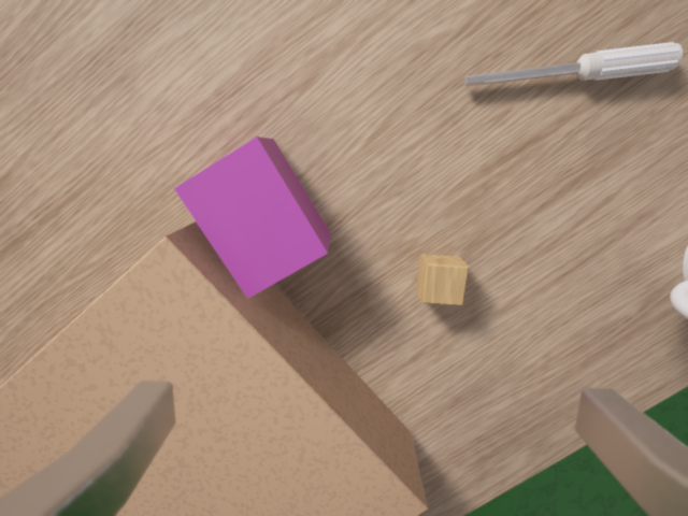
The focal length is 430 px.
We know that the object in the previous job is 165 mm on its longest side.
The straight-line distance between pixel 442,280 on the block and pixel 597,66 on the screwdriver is 143 mm.
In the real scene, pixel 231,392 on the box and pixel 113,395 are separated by 62 mm, point to point.
